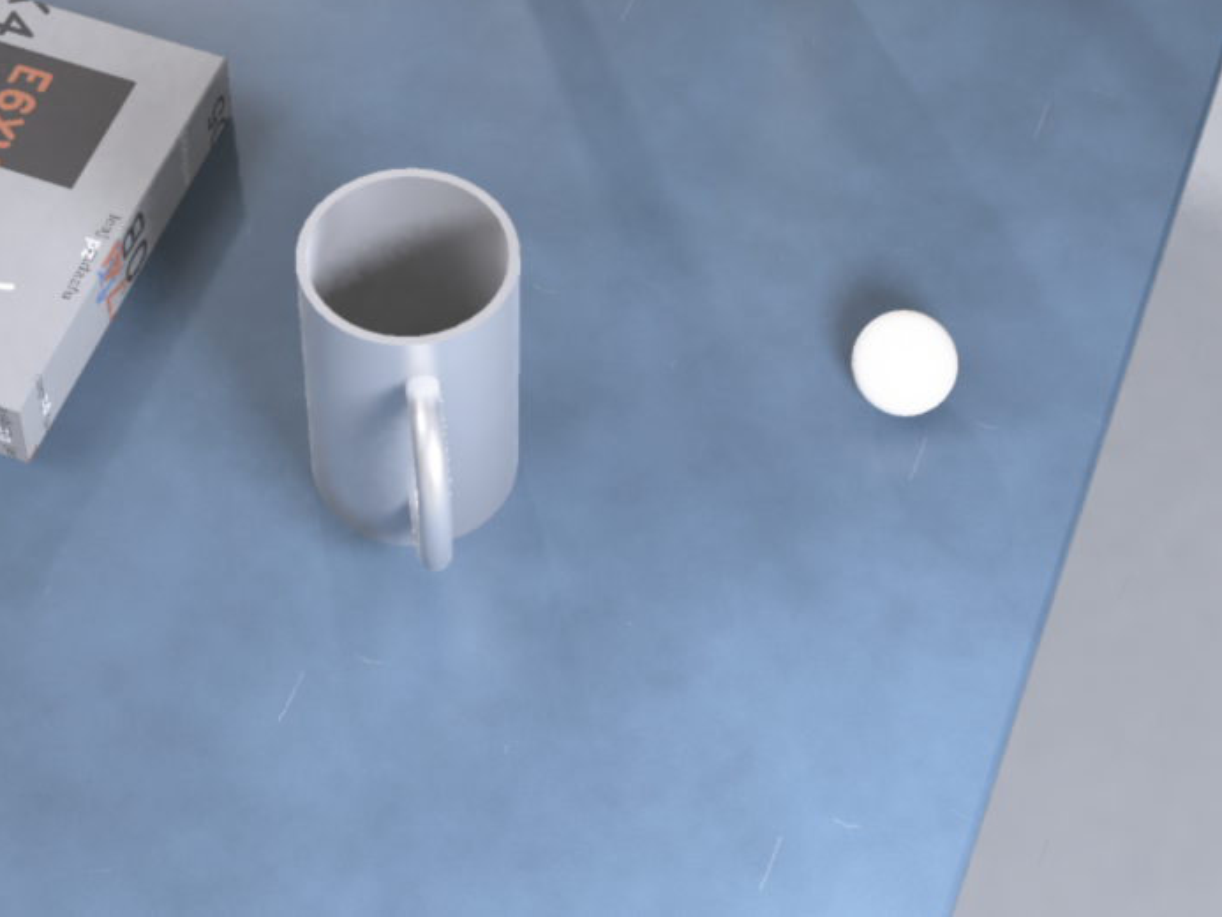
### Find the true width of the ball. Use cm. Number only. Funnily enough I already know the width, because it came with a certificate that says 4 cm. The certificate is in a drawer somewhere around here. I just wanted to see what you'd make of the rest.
4

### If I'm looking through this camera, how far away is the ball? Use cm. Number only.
122.2

